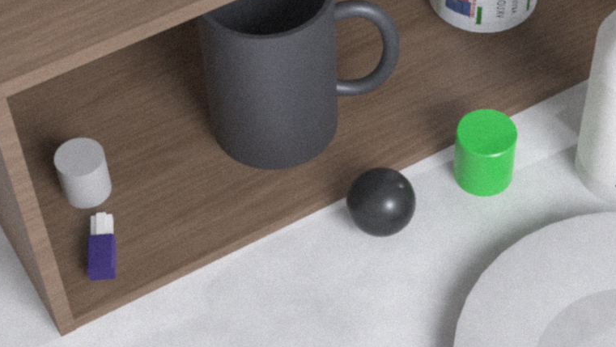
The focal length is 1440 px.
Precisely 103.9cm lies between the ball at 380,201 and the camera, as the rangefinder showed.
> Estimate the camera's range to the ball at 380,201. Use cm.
The answer is 103.9cm.
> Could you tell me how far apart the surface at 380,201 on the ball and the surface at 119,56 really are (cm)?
Straight line: 27.8cm.
